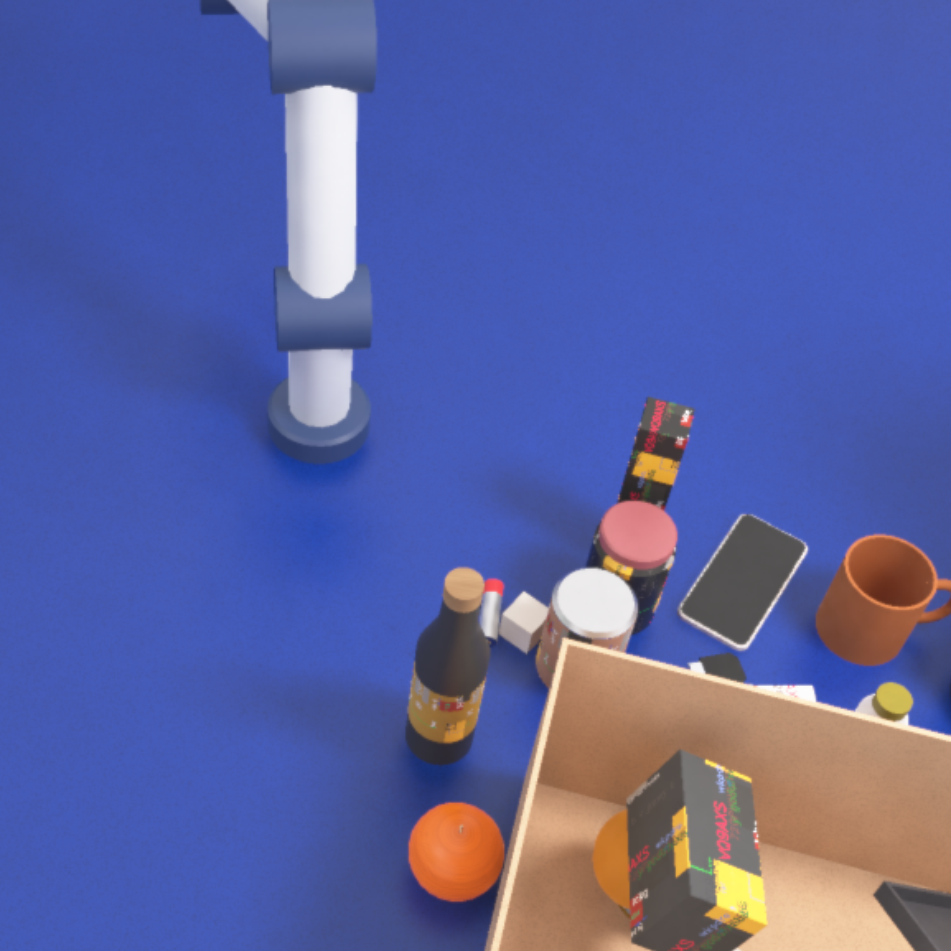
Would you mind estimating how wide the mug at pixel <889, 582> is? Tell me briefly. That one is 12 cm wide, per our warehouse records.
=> 12 cm wide.
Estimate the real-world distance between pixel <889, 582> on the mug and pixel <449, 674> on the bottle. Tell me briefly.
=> Straight line: 47.6 cm.
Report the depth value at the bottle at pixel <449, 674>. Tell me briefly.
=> 114.7 cm from the camera.
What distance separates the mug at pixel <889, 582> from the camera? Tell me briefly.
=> That's 136.4 cm.
